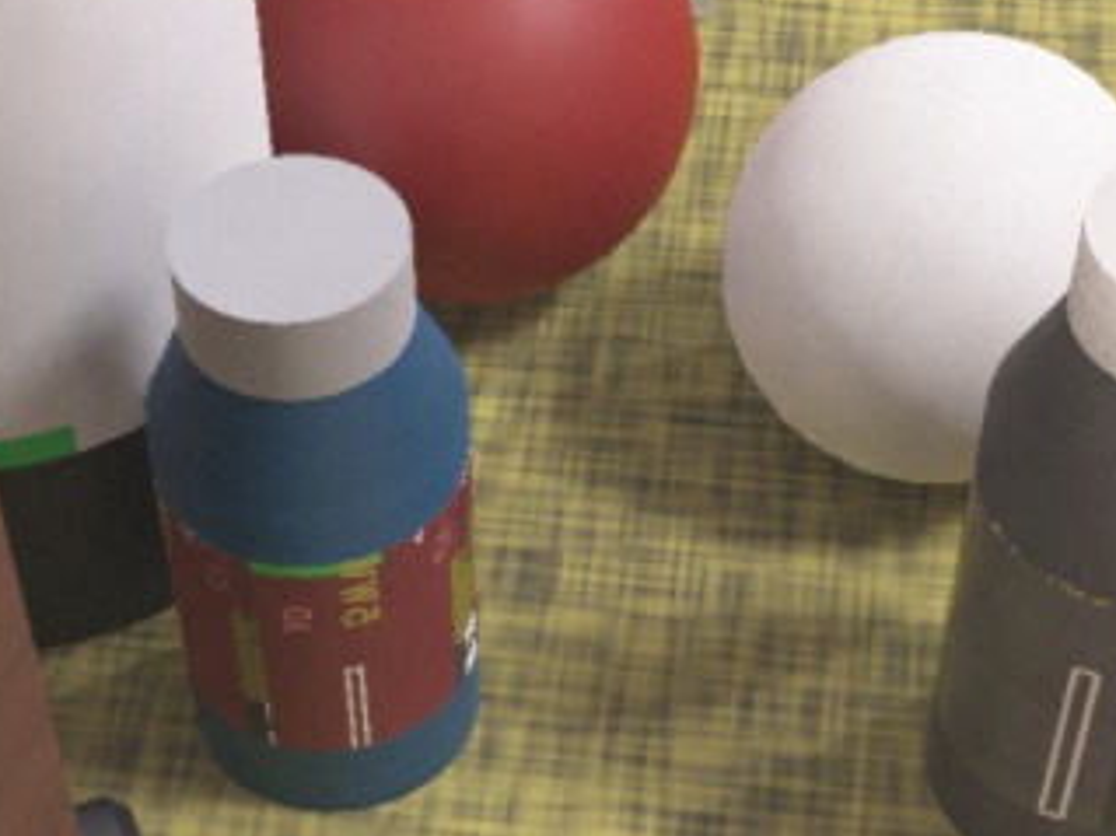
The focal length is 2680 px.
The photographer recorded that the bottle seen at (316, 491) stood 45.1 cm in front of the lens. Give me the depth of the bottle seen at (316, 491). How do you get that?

Depth ≈ 45.1 cm (given)
So the depth is 45.1 cm.
